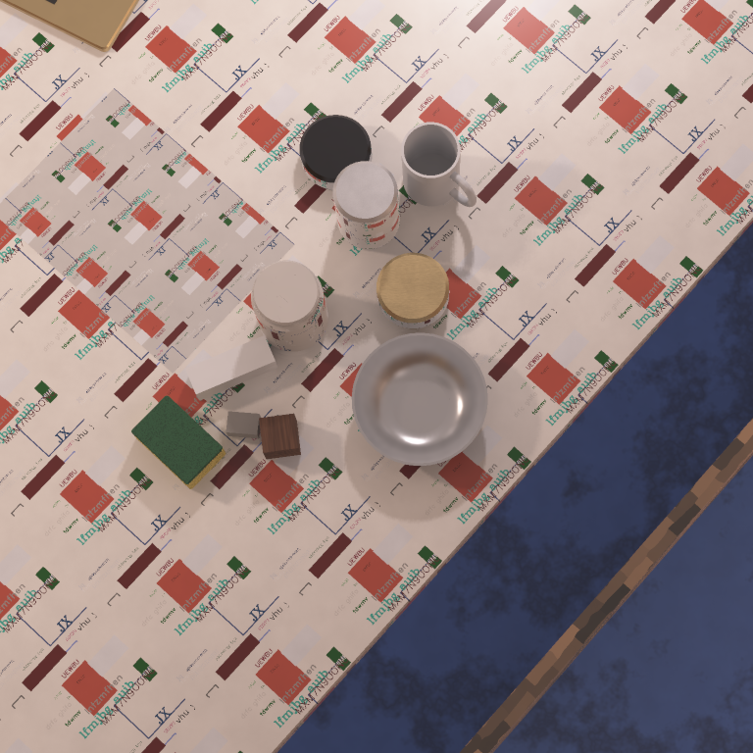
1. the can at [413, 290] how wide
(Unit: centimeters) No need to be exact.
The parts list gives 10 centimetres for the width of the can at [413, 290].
10 centimetres
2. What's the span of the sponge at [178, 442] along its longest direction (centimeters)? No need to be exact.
12 centimetres
